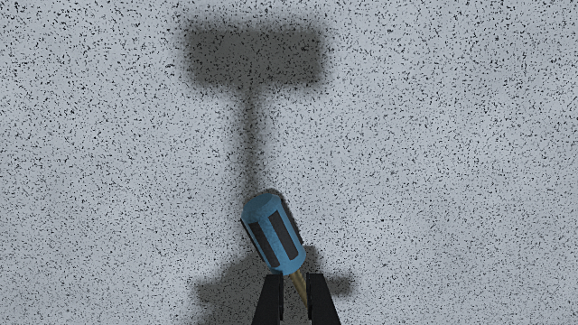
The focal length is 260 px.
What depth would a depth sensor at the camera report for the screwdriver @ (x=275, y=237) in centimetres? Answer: 13 cm
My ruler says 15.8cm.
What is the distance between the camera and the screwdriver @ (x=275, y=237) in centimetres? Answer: 15.8 cm
